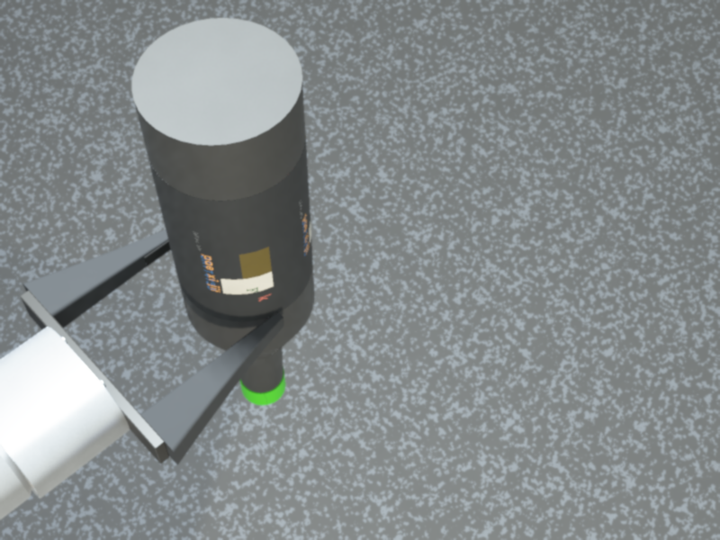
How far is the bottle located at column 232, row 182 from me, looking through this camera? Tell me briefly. Estimated at 495 mm.
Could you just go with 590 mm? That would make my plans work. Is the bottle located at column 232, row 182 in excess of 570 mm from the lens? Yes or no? no
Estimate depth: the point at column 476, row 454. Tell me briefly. Maybe 1551 mm.
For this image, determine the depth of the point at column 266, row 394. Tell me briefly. Roughly 726 mm from the viewpoint.
